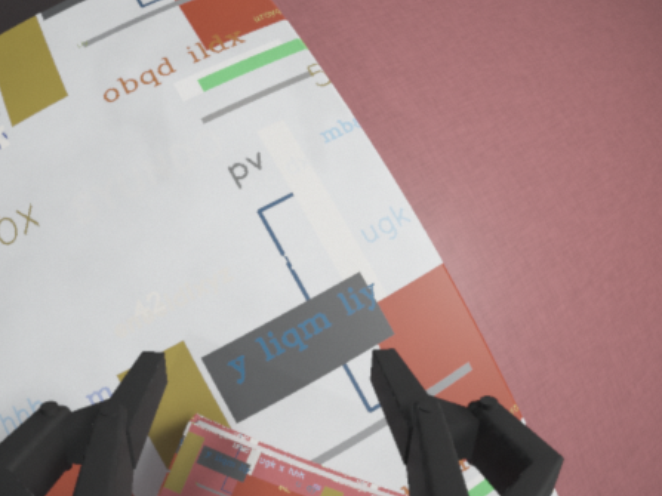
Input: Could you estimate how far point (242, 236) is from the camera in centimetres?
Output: ~21 centimeters
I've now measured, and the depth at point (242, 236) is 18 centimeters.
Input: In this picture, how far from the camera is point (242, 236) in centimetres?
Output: 18 centimeters
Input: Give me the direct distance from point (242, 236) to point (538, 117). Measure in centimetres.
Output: ~96.7 centimeters
